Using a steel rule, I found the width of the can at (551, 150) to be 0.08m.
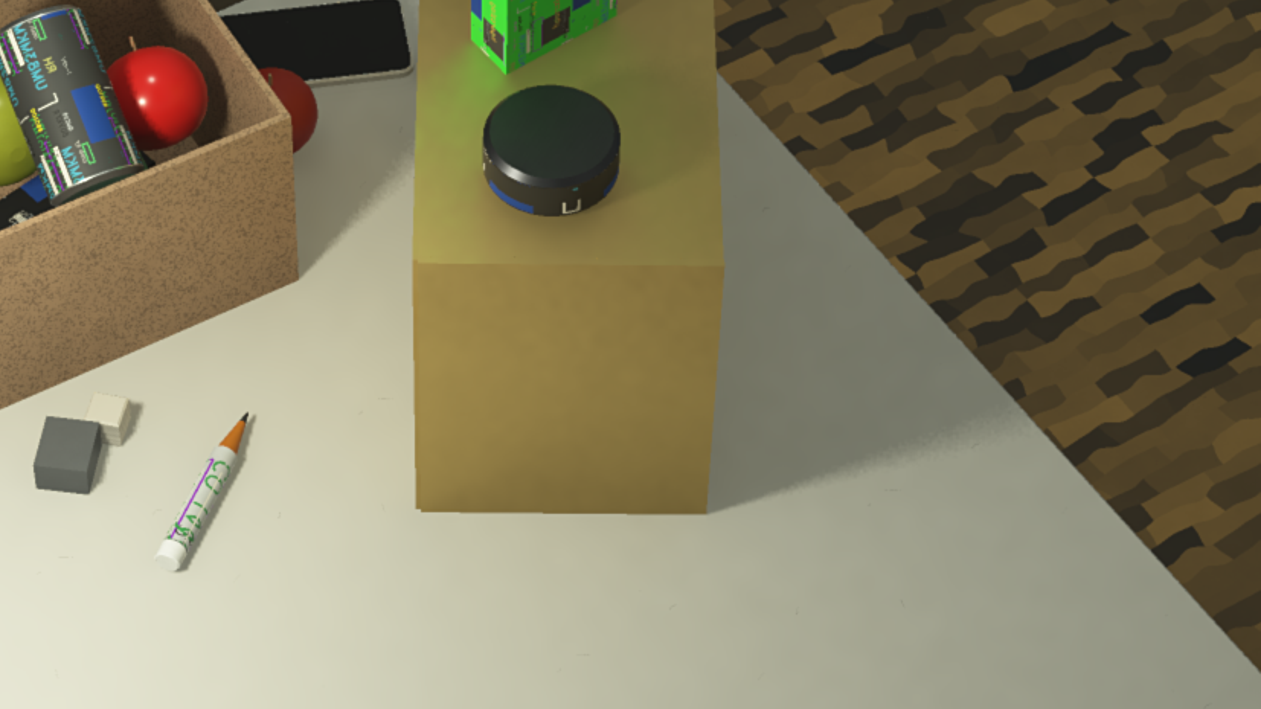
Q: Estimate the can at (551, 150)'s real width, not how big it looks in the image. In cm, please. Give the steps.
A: Physical size: about 8.0 cm (from the question)
No estimate is needed, so the answer is 8.0 cm.
